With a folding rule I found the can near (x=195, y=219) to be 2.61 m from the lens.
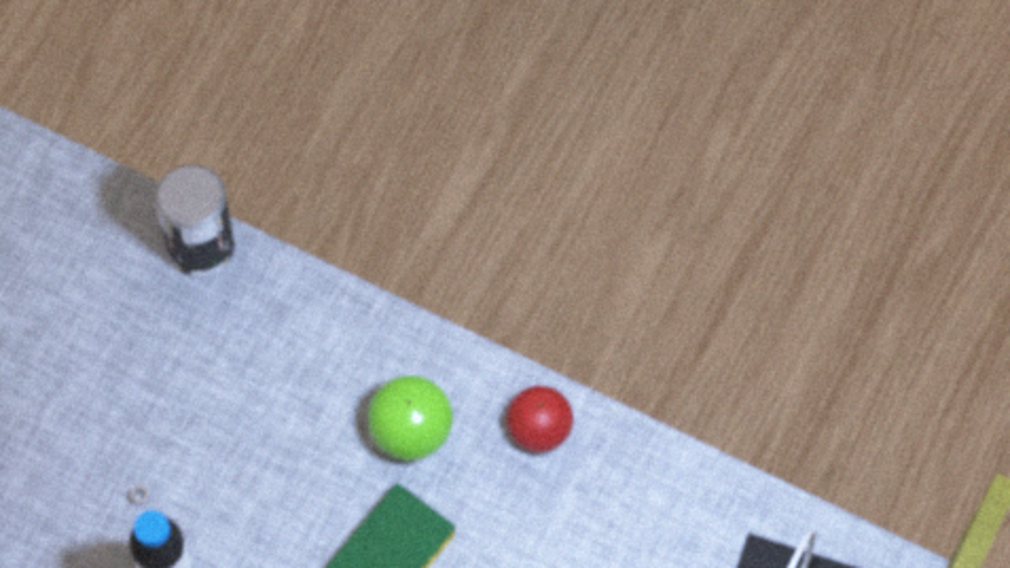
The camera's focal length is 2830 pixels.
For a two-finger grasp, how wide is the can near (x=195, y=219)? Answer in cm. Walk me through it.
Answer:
Distance from the camera = 261.0 cm (your figure)
Endpoints: (161, 228), (227, 212)
Size in the image = √((227 − 161)² + (228 − 212)²) = 68 px
Physical size = distance from the camera × size in the image ÷ focal length = 261.0 × 68 ÷ 2830 = 6.3 cm
